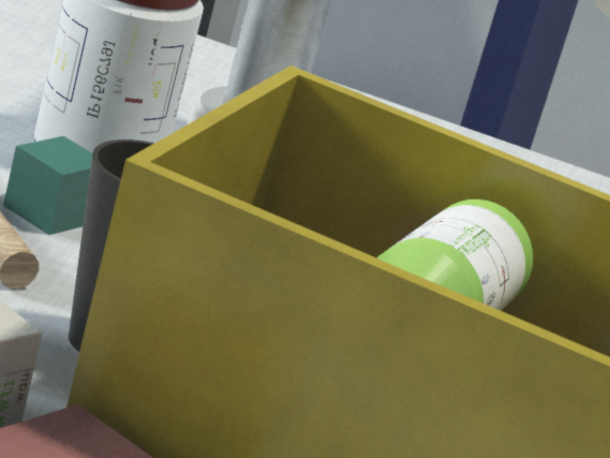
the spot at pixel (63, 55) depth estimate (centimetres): 145.2
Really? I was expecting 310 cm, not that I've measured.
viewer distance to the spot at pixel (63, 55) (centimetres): 145.2
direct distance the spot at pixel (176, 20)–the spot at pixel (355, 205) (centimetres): 23
